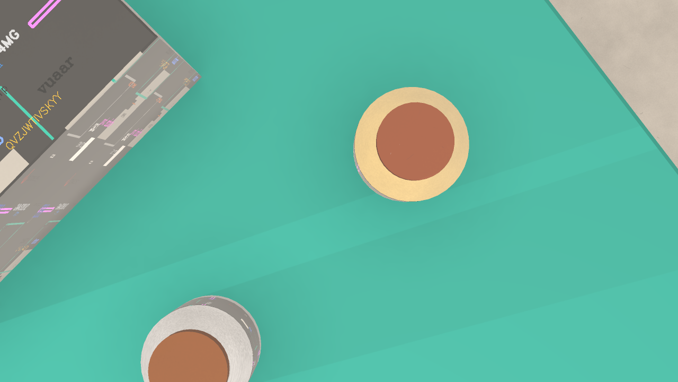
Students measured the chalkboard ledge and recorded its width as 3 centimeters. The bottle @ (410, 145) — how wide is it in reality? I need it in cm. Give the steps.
Depth: about 74.4 cm
Opposite edges: (353, 144), (469, 144)
Size in the image = 469 - 353 = 116 px
Focal length: about 1850 px
Physical size = depth * size in the image / focal length = 74.4 * 116 / 1850 = 4.7 cm
